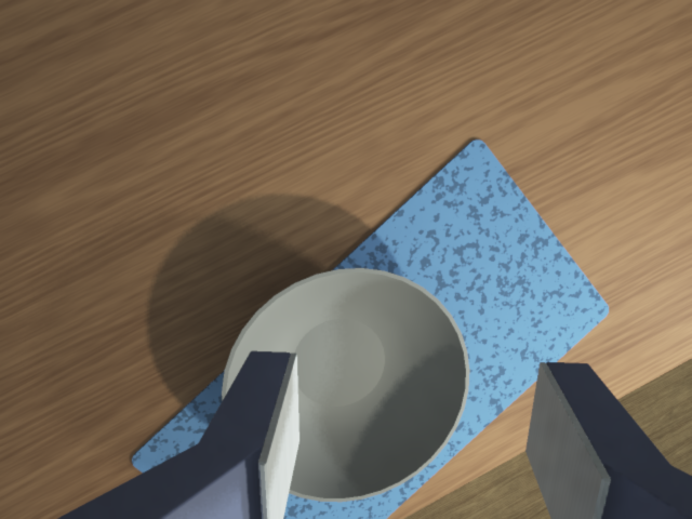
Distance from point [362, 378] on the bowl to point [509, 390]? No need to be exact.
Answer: approximately 14 cm
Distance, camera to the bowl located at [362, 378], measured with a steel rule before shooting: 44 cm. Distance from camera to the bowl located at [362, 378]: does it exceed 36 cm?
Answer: yes
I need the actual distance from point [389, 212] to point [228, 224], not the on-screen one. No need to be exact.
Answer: approximately 13 cm
